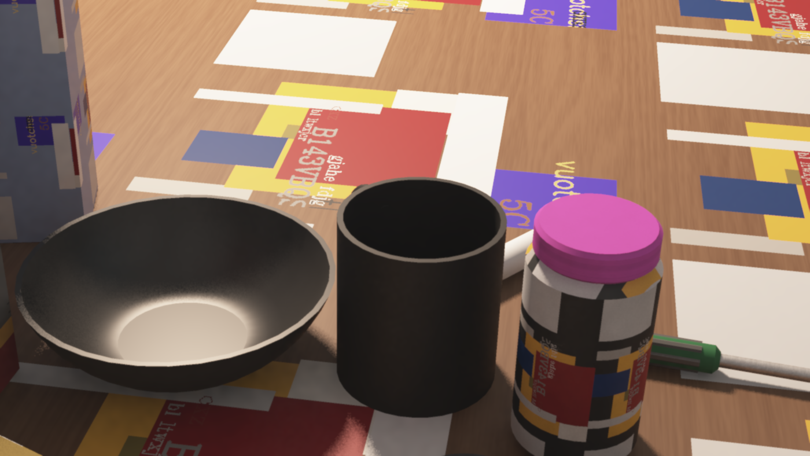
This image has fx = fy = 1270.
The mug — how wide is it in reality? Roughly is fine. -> Roughly 8 cm.
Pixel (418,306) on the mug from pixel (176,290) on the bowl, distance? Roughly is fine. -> Somewhere around 18 cm.
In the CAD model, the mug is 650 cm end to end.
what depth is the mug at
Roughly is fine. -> I'd estimate 59 cm.
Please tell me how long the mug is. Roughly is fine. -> 650 cm can't be right. It looks like about 12 cm.
